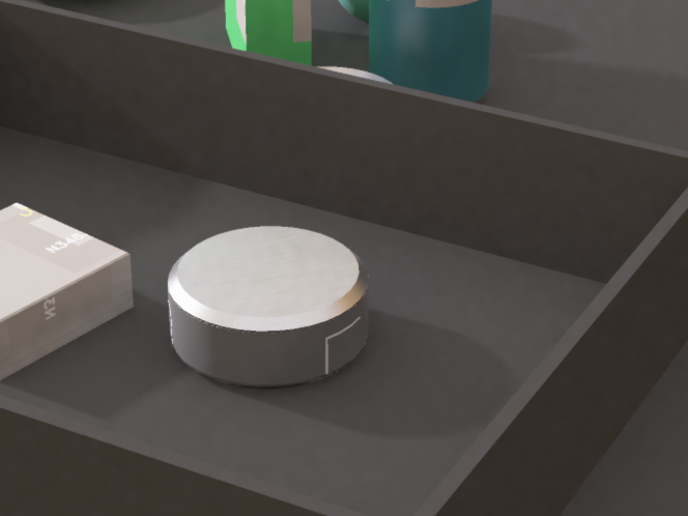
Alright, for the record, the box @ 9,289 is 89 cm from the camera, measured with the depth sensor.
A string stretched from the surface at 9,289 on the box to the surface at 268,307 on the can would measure 12.3 cm.
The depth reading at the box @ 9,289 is 89 cm.
